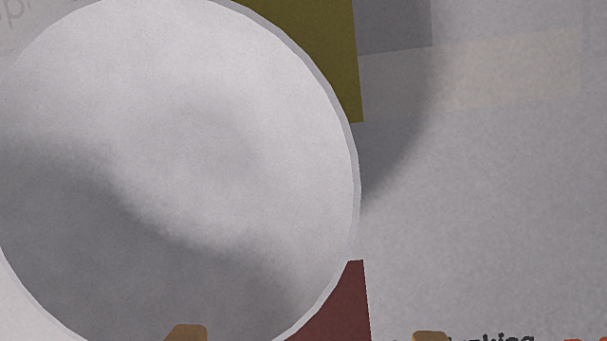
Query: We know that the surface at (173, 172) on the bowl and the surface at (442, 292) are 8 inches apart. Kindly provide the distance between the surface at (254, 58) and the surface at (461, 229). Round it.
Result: 7 inches
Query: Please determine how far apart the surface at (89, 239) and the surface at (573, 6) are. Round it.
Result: 13 inches
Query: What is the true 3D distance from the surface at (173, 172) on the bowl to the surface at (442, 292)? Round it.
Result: 8 inches
